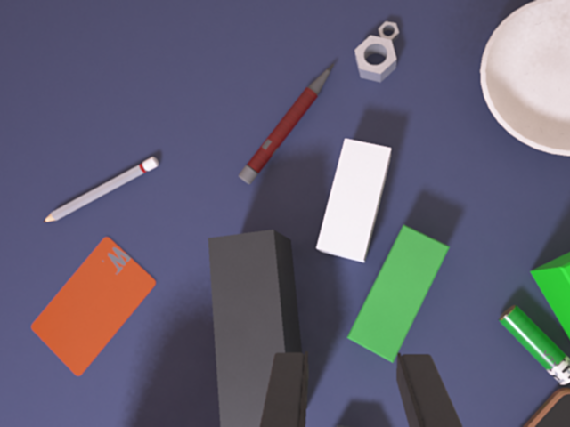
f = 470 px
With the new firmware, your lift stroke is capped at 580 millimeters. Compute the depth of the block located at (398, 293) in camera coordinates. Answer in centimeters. Looks like 28.1 cm.
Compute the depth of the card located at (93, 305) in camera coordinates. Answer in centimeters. I'd estimate 34.6 cm.
